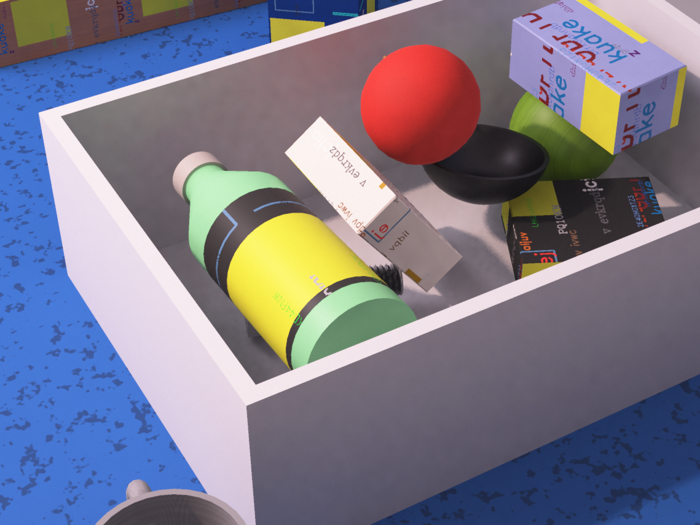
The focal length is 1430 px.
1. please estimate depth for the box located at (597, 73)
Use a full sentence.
The box located at (597, 73) has a depth from the camera of 32.7 inches.
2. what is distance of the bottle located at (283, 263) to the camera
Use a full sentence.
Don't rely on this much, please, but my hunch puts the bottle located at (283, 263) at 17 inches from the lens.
Relative to the camera, the bottle located at (283, 263) sits at a depth of 27.9 inches.
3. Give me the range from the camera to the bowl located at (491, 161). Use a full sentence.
The bowl located at (491, 161) has a depth from the camera of 35.5 inches.
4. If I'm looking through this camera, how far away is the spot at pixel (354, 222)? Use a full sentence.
Seen from the camera, the spot at pixel (354, 222) lies at a depth of 30.2 inches.
